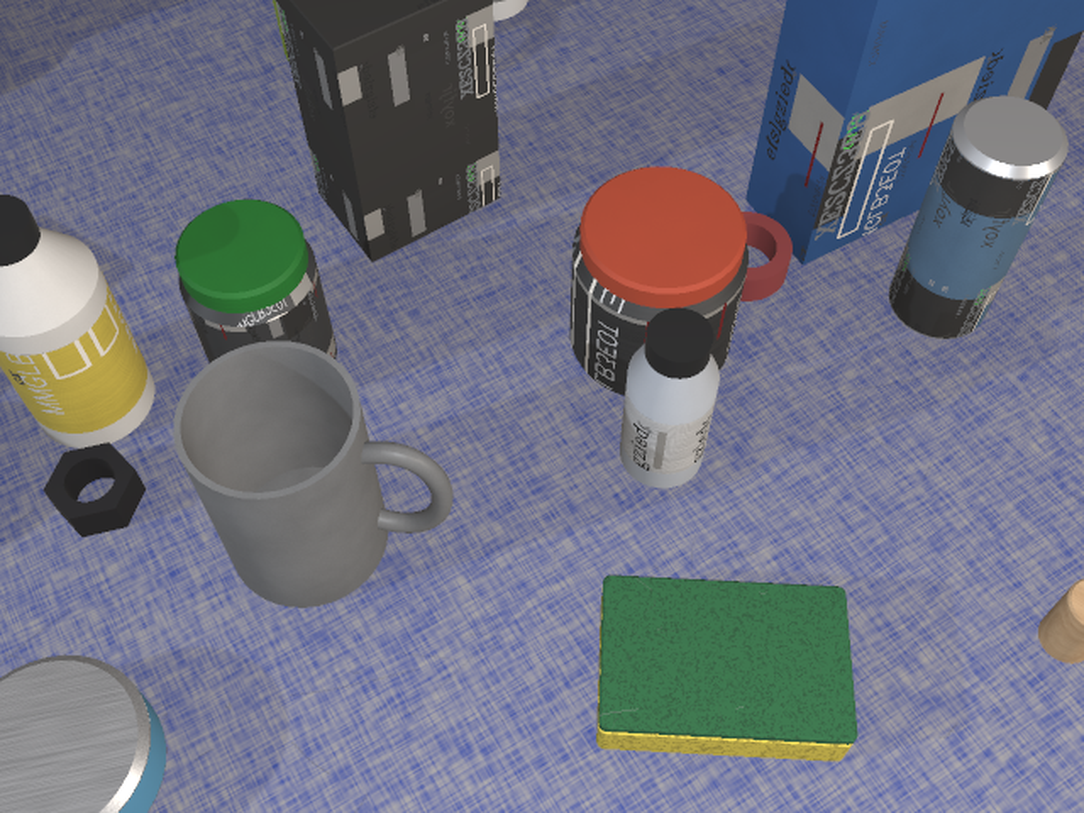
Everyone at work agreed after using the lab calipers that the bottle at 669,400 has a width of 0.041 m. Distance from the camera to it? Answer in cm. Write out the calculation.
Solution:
Actual size = 4.1 cm (given)
Endpoints: (626, 389), (714, 406)
Apparent size = sqrt((714 - 626)^2 + (406 - 389)^2) = 90 px
Focal length ≈ 1230 px
Distance = focal length * actual size / apparent size = 1230 * 4.1 / 90 = 56.0 cm
